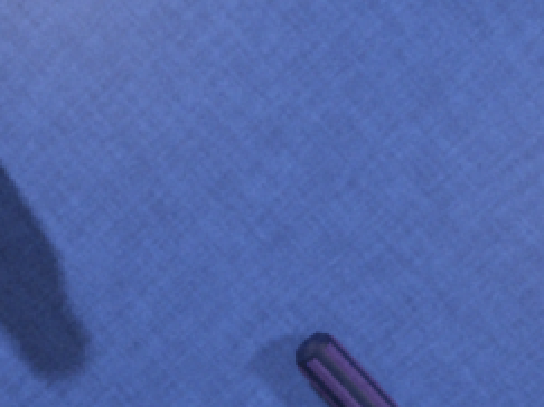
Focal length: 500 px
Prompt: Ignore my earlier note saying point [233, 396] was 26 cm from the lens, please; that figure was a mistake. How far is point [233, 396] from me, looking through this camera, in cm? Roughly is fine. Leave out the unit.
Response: 21

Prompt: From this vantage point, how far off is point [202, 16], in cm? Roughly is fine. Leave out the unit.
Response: 23

